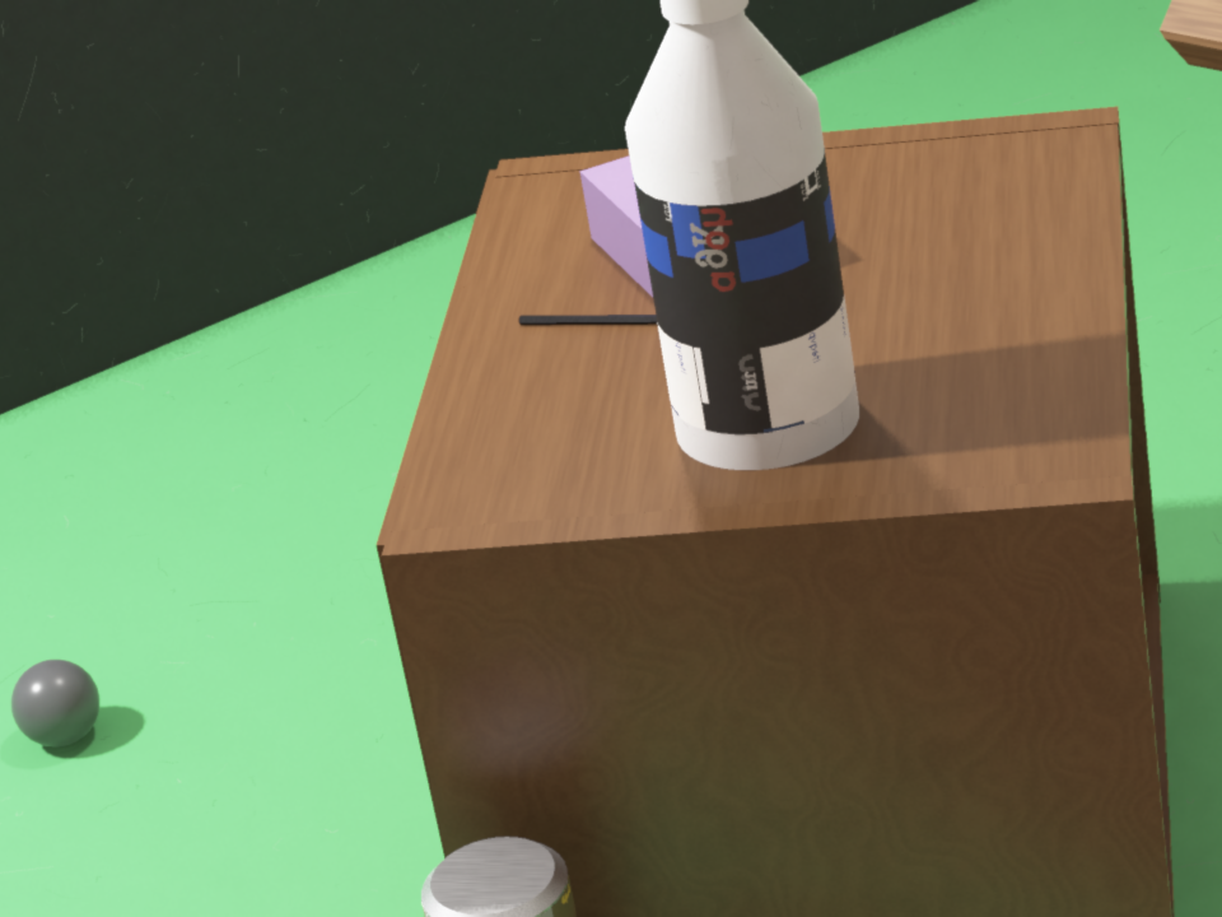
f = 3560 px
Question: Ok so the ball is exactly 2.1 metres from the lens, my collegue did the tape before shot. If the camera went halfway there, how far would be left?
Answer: 1.05 metres

